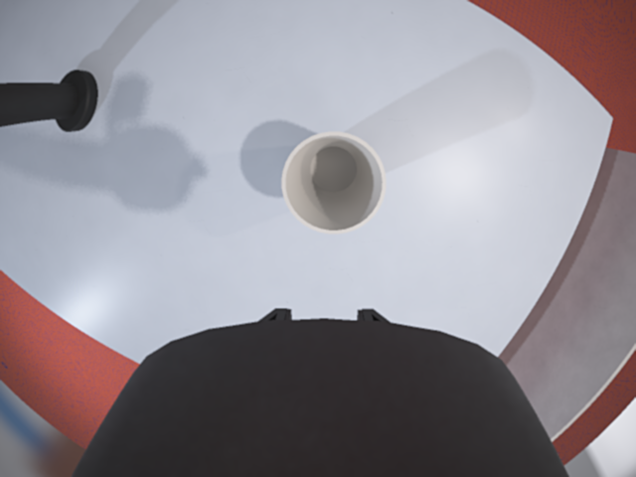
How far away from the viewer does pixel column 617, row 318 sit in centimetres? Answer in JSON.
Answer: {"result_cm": 26.8}
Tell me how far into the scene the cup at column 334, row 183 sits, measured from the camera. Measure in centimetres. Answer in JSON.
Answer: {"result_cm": 30.1}
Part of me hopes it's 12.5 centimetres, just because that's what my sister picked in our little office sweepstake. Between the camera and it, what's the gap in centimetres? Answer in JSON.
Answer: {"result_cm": 30.1}
